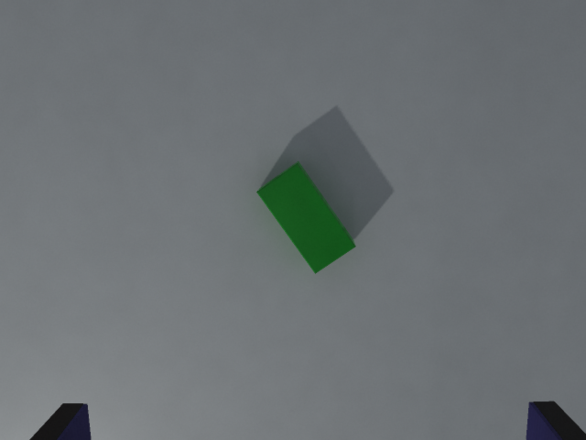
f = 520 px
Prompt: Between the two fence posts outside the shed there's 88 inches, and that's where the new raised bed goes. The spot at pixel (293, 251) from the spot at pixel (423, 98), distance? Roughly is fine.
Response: around 6 inches

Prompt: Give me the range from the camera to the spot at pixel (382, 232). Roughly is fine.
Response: around 17 inches

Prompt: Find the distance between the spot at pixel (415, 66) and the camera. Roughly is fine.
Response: around 16 inches

